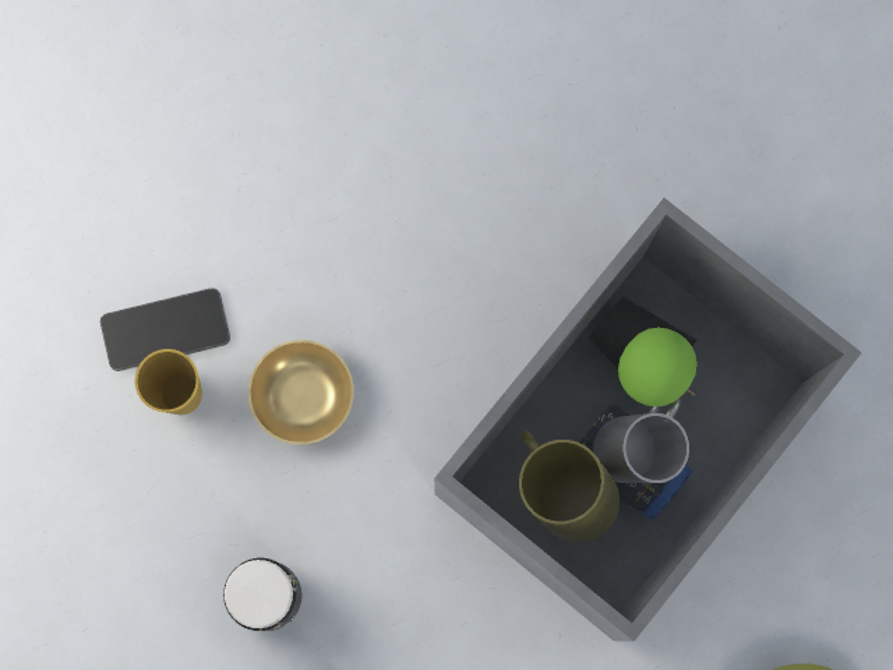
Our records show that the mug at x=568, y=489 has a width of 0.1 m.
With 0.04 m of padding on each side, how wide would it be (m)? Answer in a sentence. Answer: That would be 0.18 m.
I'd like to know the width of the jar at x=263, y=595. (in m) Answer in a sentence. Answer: The width of the jar at x=263, y=595 is 0.08 m.
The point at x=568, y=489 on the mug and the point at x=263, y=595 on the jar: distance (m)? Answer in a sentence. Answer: Taking depth into account, the point at x=568, y=489 on the mug and the point at x=263, y=595 on the jar are 0.34 m apart.
